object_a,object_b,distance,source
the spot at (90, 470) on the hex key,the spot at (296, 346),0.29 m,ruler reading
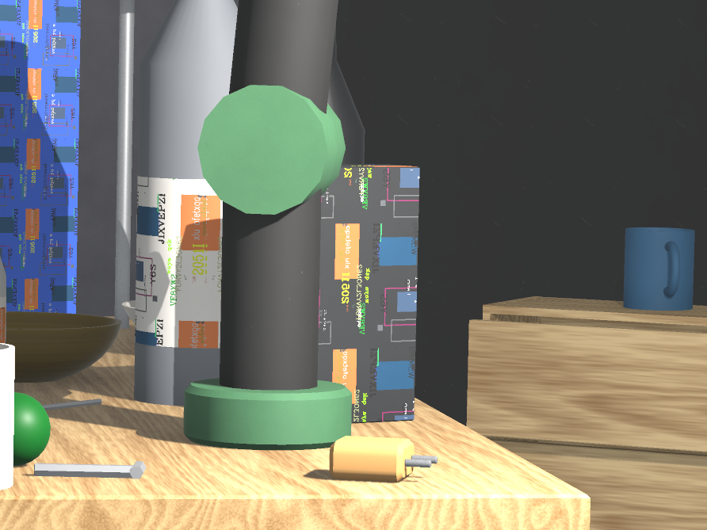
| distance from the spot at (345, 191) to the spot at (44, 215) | 0.61 m |
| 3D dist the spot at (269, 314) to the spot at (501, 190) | 5.25 m |
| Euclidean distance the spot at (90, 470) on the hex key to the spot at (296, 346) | 0.29 m |
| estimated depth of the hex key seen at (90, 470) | 2.59 m |
